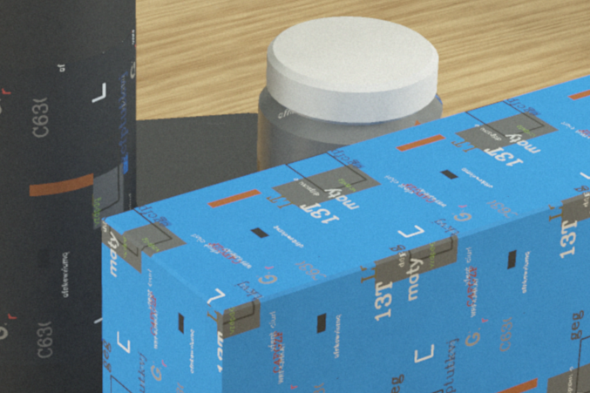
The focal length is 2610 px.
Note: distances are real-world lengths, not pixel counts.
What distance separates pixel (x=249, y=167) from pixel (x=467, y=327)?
approximately 41.6 cm
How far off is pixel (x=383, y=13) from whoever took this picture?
approximately 123.7 cm
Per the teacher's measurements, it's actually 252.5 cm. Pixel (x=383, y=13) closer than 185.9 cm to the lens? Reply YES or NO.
NO
